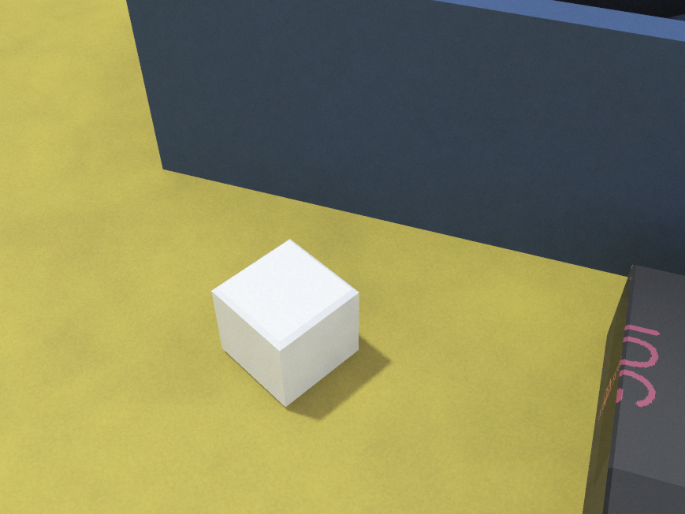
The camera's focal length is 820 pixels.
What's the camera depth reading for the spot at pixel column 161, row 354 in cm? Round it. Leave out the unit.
22

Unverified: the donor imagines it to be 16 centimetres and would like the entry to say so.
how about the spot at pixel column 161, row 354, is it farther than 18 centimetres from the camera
Yep.

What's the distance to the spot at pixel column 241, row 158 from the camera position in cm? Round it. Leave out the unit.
25

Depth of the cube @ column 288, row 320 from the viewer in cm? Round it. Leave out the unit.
19

